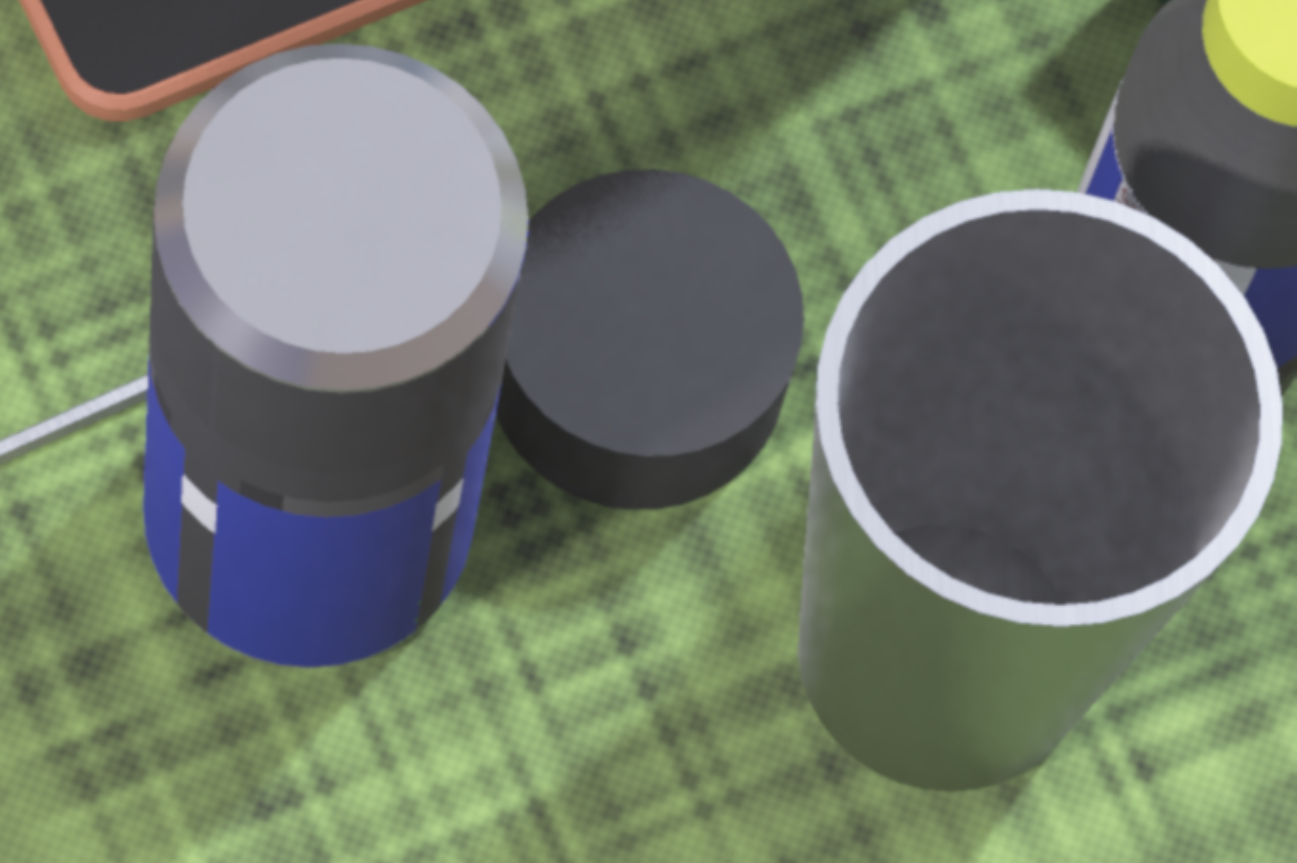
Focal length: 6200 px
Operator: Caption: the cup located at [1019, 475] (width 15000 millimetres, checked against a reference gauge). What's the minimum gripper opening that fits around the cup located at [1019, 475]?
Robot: It looks closer to 64 millimetres, so I'd double-check that 15000 millimetres.
